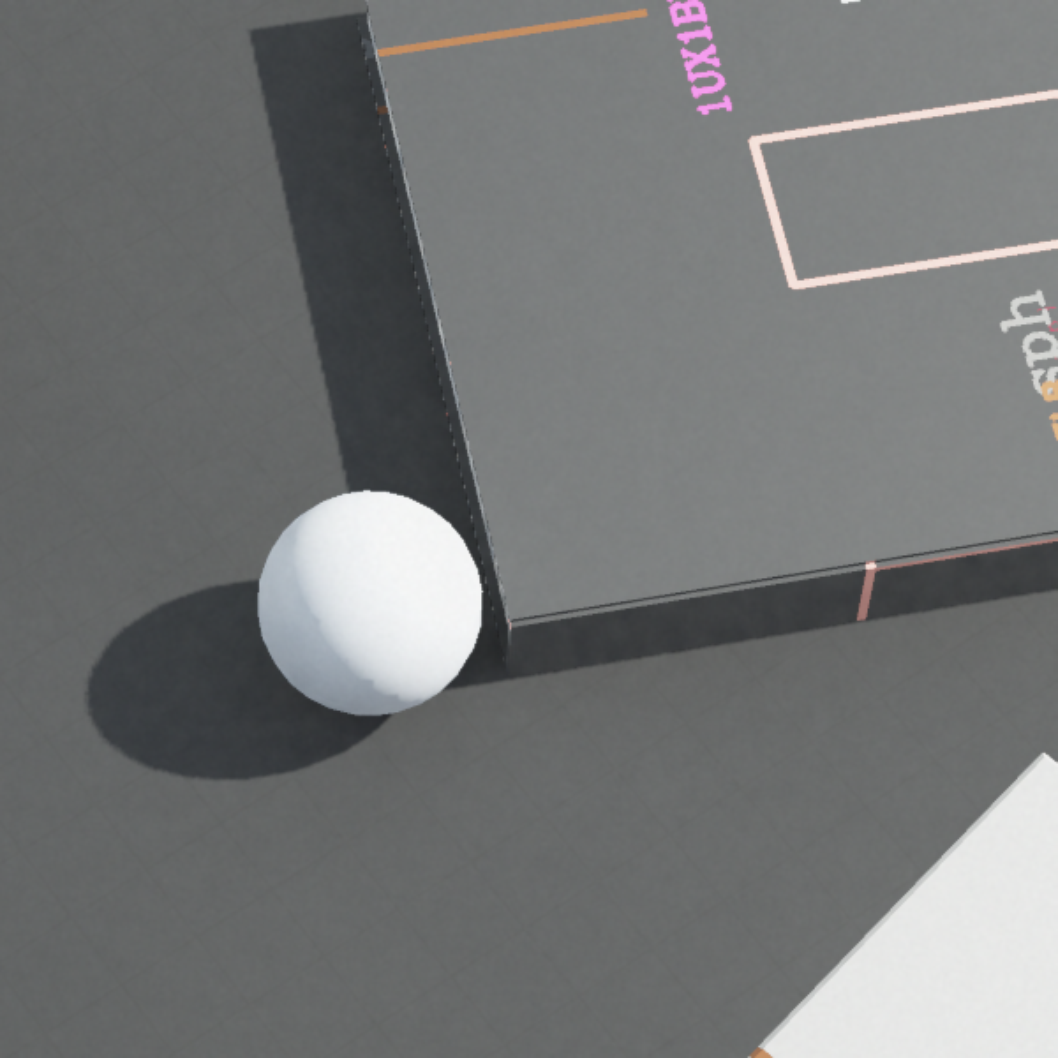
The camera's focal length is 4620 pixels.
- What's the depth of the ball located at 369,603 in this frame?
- It's roughly 80.1 cm from the lens.
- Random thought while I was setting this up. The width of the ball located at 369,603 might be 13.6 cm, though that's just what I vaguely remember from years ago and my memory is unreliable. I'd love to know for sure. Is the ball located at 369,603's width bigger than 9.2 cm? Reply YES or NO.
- NO.
